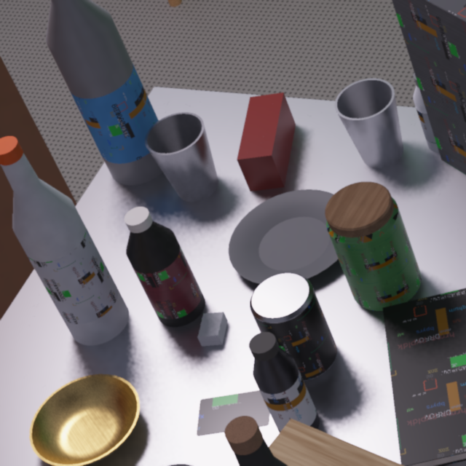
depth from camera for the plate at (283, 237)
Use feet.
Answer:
7.2
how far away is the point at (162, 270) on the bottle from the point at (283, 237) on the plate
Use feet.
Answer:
0.6
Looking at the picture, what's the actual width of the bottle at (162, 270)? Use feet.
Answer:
0.2
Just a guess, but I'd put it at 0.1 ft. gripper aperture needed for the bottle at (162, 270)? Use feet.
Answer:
0.2
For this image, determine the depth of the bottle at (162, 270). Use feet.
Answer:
6.8
